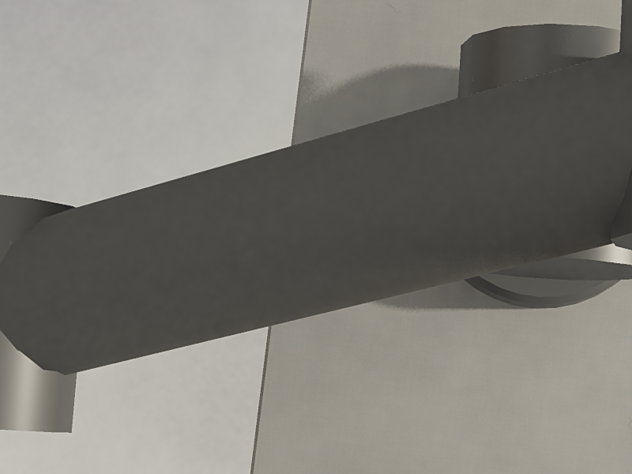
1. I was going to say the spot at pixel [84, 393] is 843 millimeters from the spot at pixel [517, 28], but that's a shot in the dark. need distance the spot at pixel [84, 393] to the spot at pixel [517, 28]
It comes to 1090 millimeters.
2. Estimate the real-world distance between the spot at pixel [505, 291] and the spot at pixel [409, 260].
About 187 millimeters apart.
